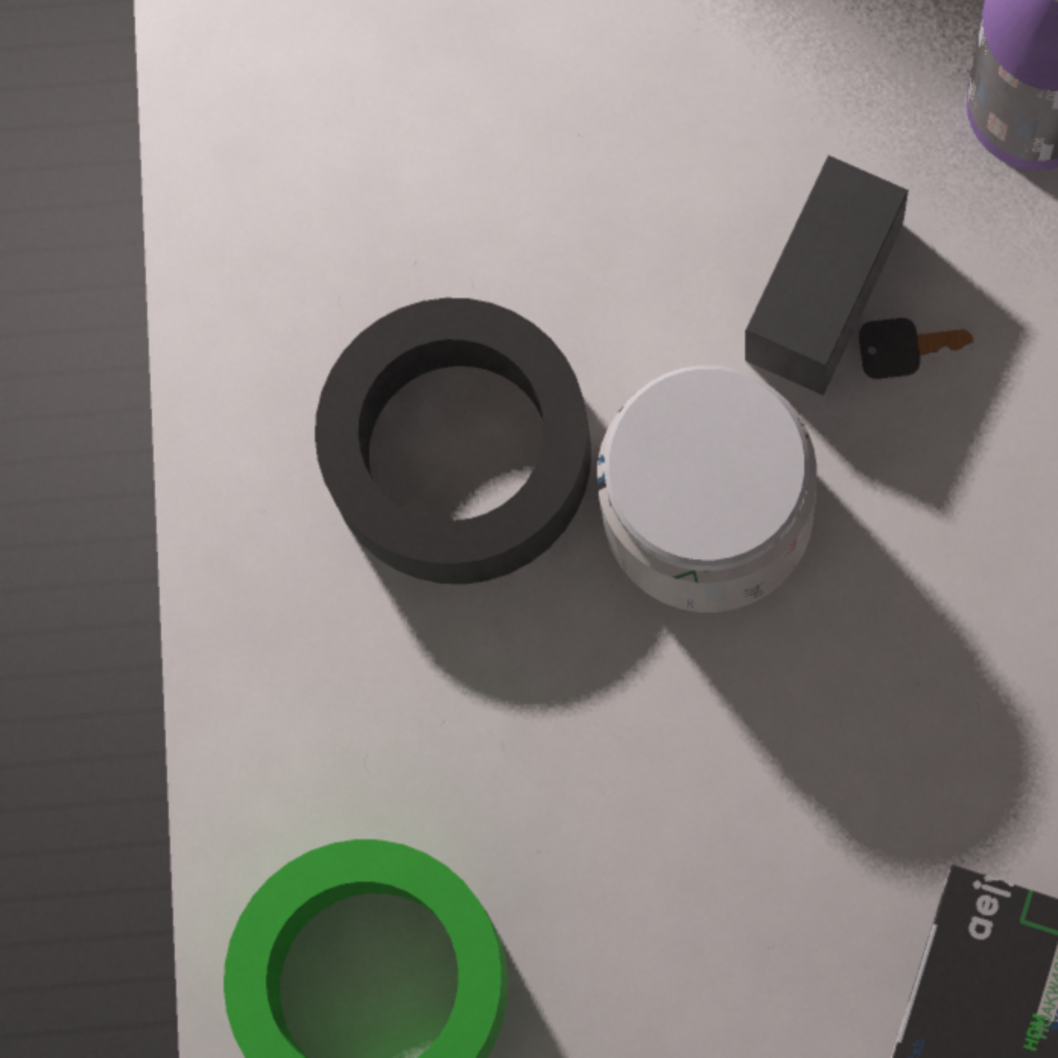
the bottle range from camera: 1.49 m.
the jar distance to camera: 1.5 m.
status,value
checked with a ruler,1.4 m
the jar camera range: 1.4 m.
